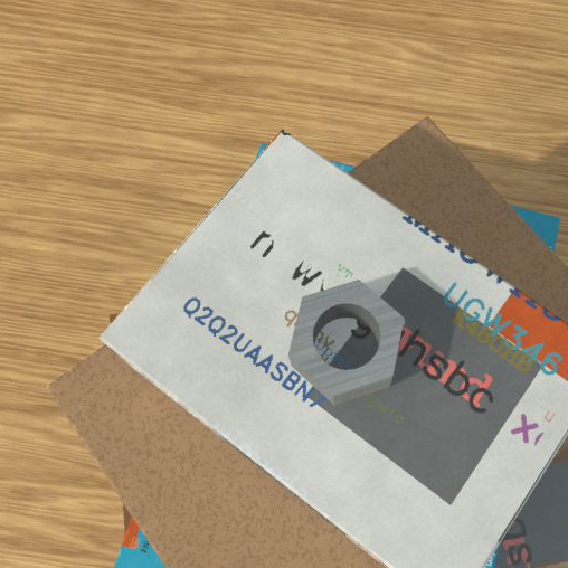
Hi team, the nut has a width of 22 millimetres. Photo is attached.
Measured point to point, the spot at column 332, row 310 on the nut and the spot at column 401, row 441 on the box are 32 millimetres apart.
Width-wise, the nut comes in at 22 millimetres.
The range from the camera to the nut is 176 millimetres.
